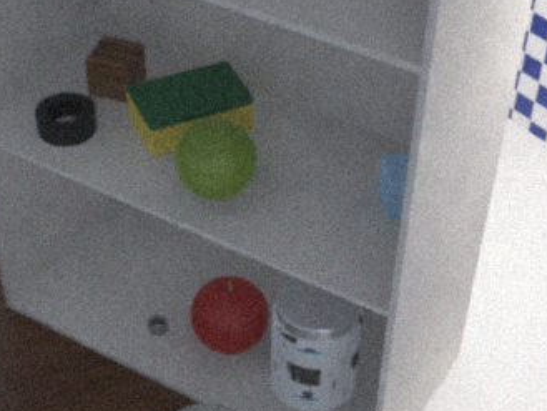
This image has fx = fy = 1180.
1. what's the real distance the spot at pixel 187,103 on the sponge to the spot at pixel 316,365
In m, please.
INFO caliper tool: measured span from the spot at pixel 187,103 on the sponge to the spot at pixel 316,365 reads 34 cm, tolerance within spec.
0.34 m.
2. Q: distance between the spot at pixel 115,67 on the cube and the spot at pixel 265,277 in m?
About 0.393 m.
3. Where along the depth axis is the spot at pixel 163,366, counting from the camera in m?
About 1.506 m.
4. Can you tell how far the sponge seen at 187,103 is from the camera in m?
About 1.352 m.
